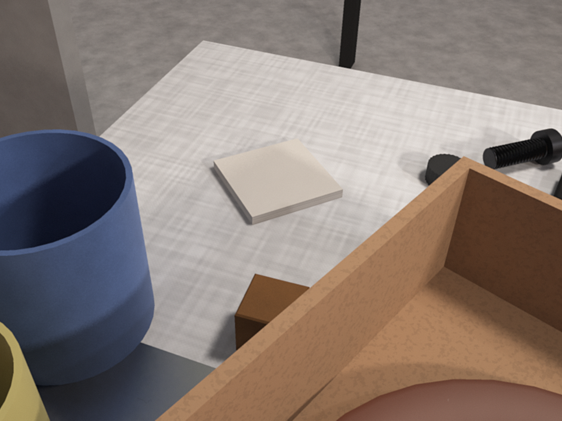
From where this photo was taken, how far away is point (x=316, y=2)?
Approx. 254.3cm

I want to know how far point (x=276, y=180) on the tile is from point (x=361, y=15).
Approx. 218.1cm

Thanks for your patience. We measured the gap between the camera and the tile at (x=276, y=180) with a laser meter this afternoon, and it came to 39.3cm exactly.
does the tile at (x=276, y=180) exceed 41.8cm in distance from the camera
No

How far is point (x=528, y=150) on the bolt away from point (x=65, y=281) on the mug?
Approx. 29.6cm

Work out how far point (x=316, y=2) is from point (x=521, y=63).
Approx. 78.1cm

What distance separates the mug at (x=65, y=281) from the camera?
Approx. 24.8cm

